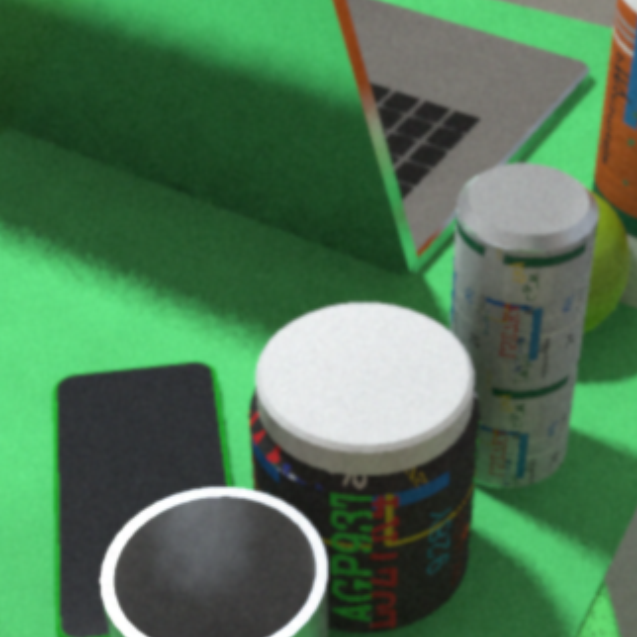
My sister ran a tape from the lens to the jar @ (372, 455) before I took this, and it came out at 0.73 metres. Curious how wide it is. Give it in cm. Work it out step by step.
Distance from the camera ≈ 73.0 cm (as stated)
Edge pixels: (252, 467), (475, 467)
Size in pixels = 475 − 252 = 223 px
Focal length ≈ 1460 px
Physical size = distance from the camera × size in pixels ÷ focal length = 73.0 × 223 ÷ 1460 = 11.2 cm
